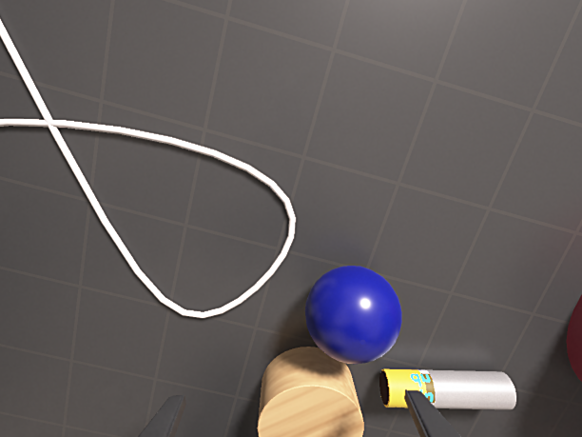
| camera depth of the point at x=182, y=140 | 151 millimetres |
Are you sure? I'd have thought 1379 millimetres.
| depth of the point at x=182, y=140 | 151 millimetres |
